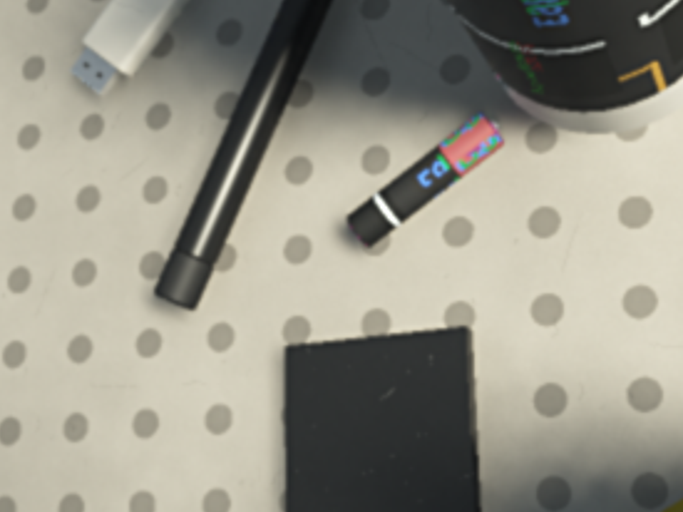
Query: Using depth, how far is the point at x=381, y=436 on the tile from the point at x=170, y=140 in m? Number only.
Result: 0.112
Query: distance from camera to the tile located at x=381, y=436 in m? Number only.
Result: 0.297
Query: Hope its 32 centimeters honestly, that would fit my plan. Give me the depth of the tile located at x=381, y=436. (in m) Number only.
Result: 0.297
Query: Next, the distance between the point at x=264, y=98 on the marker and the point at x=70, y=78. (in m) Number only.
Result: 0.075
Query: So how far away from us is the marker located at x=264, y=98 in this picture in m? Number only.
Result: 0.329
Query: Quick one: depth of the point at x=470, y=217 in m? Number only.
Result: 0.31
